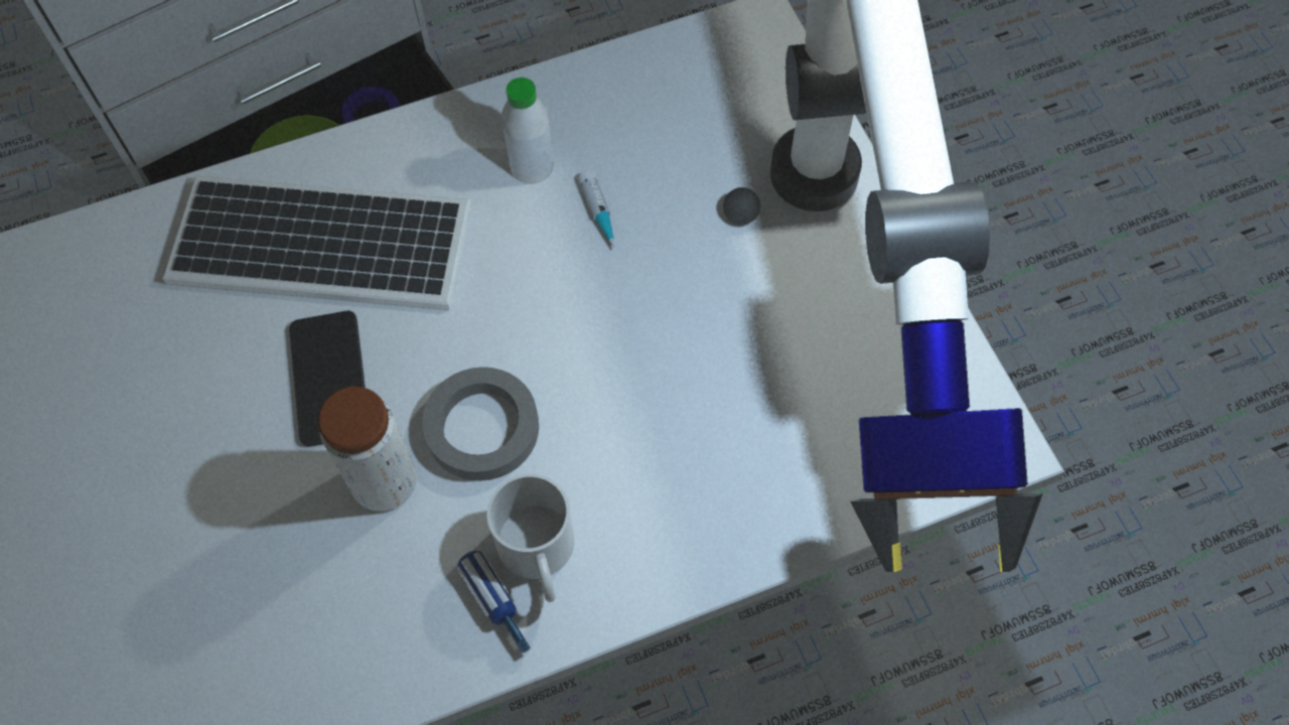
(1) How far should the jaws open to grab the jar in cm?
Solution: I'd say 6 centimeters.
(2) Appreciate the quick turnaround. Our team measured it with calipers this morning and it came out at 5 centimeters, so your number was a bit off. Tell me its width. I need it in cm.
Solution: It's 5 centimeters, as stated.
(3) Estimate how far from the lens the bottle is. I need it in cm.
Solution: The camera is 109 centimeters from the bottle.
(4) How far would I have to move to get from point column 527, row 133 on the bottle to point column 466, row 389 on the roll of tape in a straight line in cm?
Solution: Straight line: 22 centimeters.
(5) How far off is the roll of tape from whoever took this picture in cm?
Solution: 105 centimeters from the camera.
